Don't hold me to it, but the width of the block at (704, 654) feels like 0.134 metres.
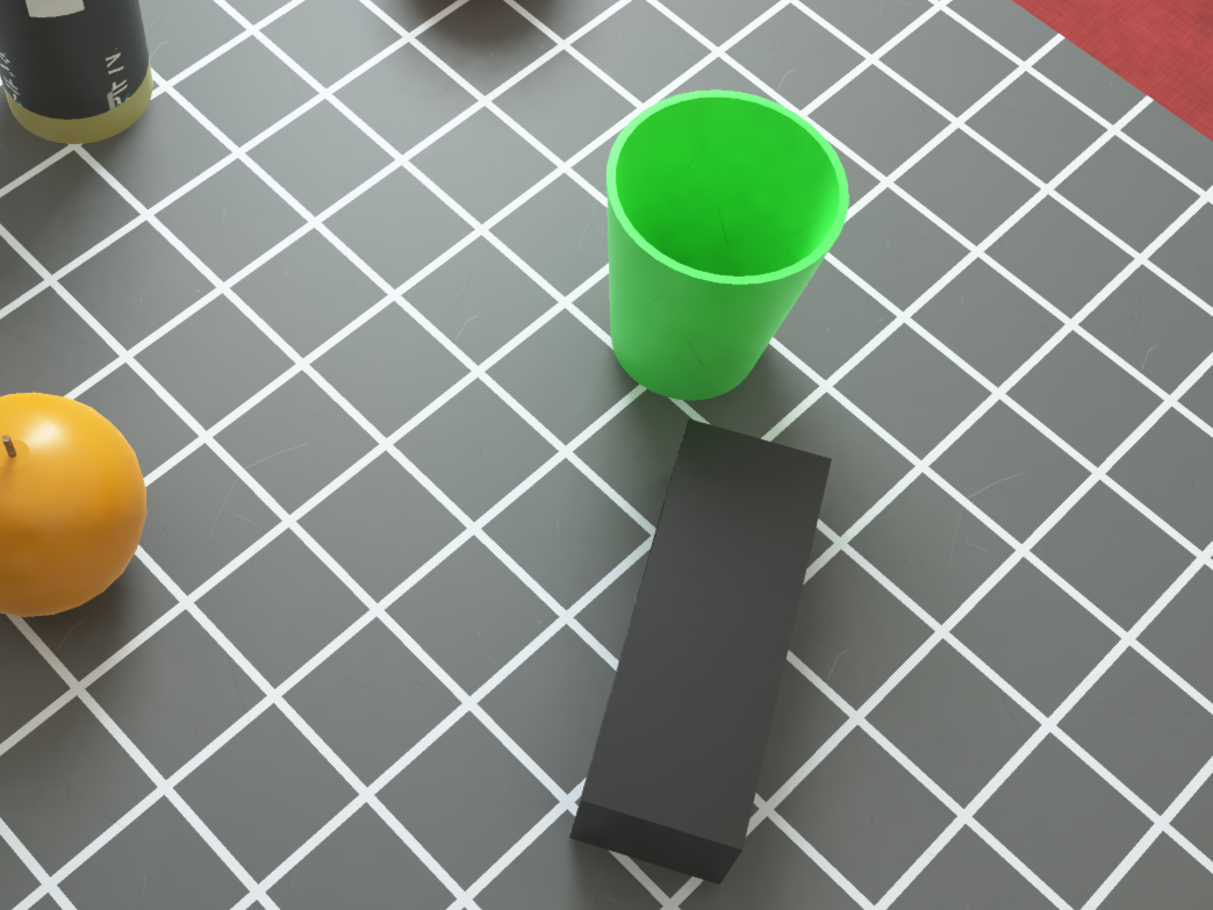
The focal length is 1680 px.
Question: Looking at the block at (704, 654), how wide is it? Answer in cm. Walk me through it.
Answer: Depth: about 53.2 cm
Edge pixels: (627, 630), (781, 673)
Apparent size = sqrt((781 - 627)^2 + (673 - 630)^2) = 160 px
Real size = depth * apparent size / focal length = 53.2 * 160 / 1680 = 5.1 cm
